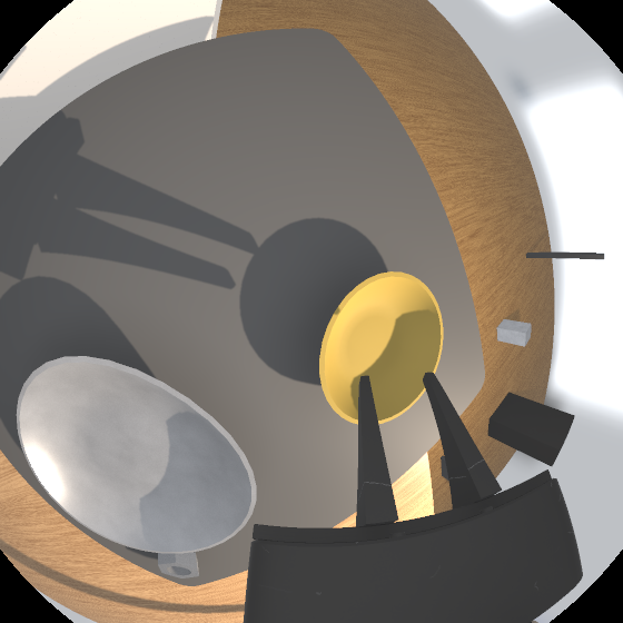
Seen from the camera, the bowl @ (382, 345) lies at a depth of 7 inches.
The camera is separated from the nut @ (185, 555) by 5 inches.
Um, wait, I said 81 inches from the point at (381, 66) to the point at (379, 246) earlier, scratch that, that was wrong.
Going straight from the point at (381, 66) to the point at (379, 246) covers 77 inches.
